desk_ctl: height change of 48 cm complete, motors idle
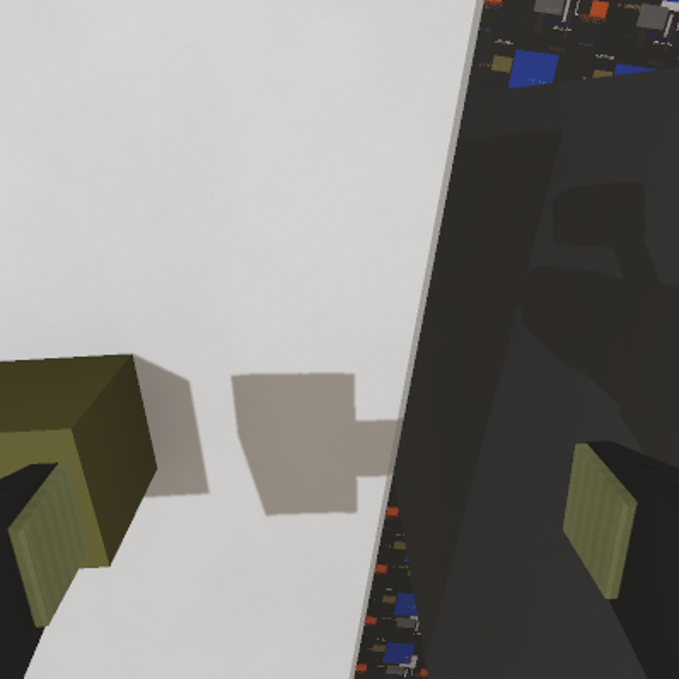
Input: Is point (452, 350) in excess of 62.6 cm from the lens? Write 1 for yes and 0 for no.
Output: 1
